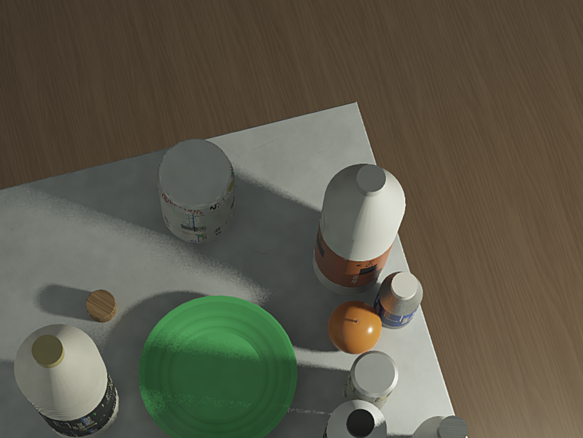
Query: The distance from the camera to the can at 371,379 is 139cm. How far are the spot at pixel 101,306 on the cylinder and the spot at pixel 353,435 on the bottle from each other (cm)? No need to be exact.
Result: Straight line: 33cm.
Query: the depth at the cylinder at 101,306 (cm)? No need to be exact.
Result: The camera is 150cm from the cylinder at 101,306.
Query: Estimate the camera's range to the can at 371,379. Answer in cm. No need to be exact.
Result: From what you told me, 139cm.
